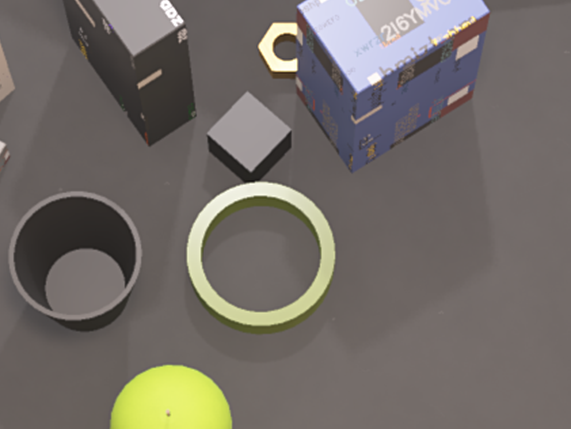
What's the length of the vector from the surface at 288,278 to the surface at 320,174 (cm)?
about 7 cm
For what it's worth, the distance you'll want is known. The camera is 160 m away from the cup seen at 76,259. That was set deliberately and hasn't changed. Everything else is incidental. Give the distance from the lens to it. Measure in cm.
That 160 m doesn't fit this picture. I'd estimate 159 cm.
